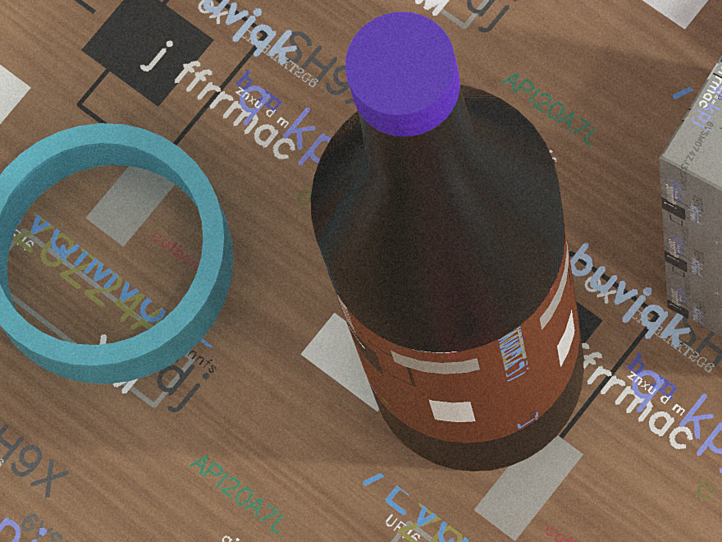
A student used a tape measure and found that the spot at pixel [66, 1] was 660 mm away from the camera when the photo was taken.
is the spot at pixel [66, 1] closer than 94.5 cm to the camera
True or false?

true

